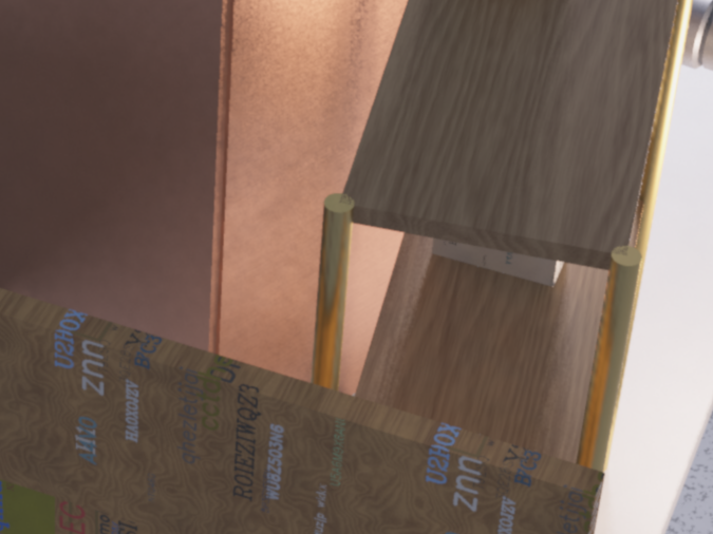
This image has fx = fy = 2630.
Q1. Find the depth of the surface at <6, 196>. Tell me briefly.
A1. About 205 centimetres.

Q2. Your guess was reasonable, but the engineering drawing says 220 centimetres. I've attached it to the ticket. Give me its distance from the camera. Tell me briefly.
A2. Using the given value, 220 centimetres.

